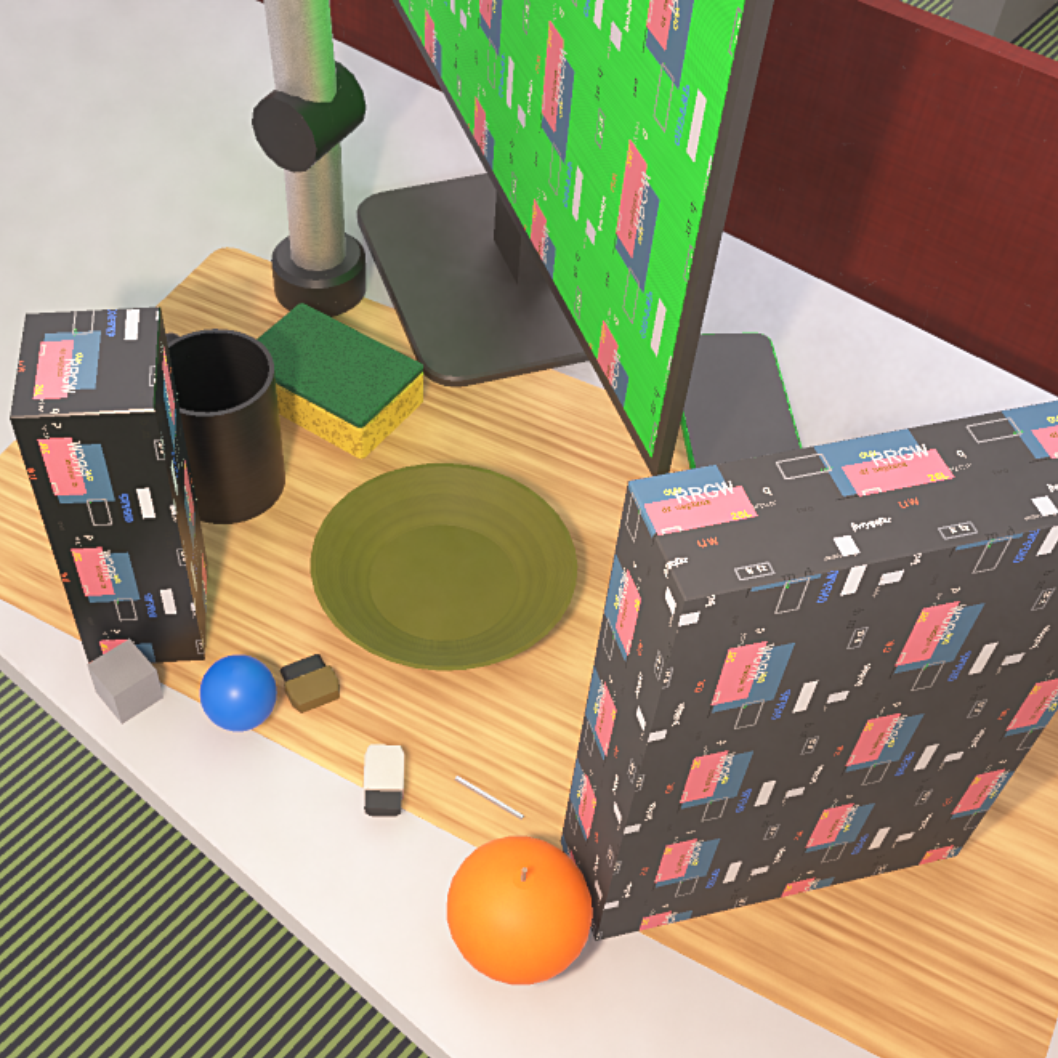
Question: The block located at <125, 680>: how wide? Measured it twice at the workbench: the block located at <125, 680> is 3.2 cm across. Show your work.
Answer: Real span ~ 3.2 cm, as given
Answer: 3.2 cm
